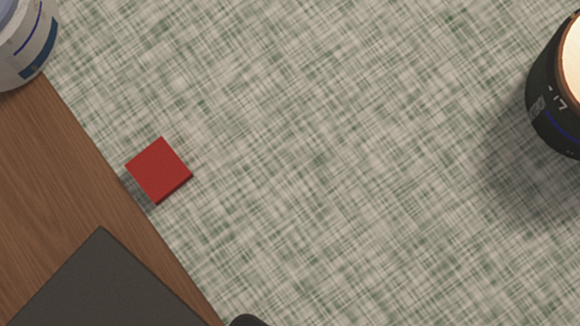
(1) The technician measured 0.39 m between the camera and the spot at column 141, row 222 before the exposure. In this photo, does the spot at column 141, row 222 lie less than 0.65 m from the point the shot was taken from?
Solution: Yes
